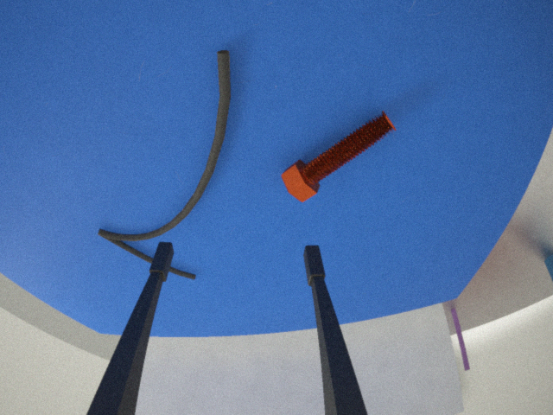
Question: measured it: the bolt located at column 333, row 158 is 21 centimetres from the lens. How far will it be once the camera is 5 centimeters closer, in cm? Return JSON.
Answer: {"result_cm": 16}

